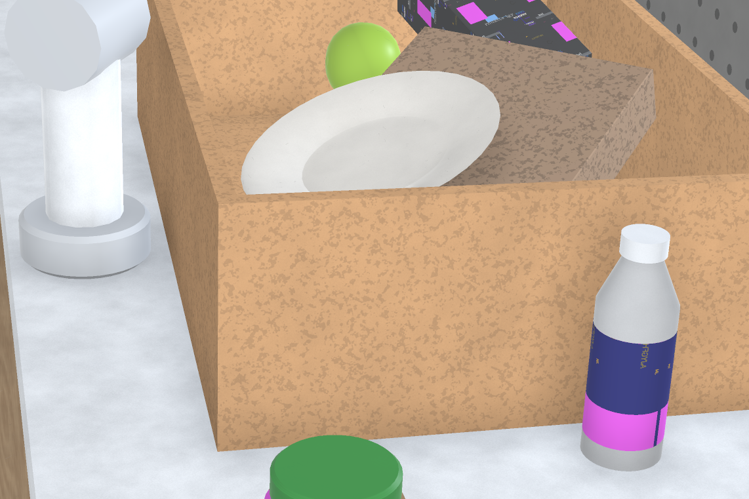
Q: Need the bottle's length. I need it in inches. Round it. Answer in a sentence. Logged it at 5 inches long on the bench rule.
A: The longest visible dimension of the bottle is 5 inches.
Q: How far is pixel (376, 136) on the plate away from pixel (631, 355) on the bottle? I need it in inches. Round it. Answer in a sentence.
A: A string stretched from pixel (376, 136) on the plate to pixel (631, 355) on the bottle would measure 9 inches.
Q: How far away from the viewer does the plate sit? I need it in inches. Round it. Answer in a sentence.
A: The camera sees the plate at a depth of 38 inches.
